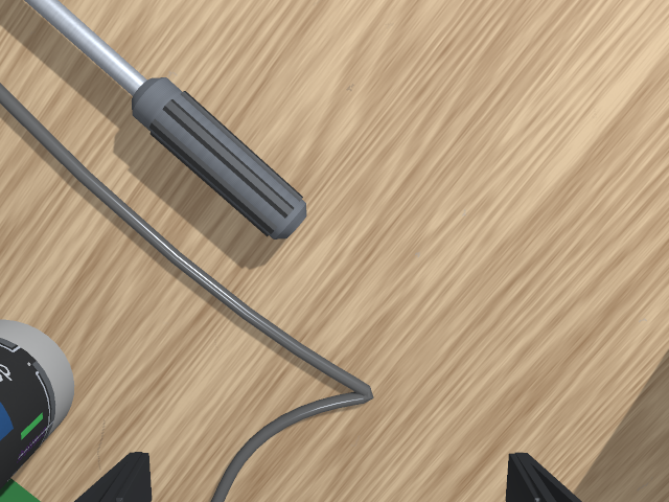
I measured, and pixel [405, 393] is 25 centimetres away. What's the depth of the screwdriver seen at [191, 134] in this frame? approximately 20.6 centimetres
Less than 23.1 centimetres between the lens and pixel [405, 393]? no
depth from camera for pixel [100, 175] approximately 22.9 centimetres
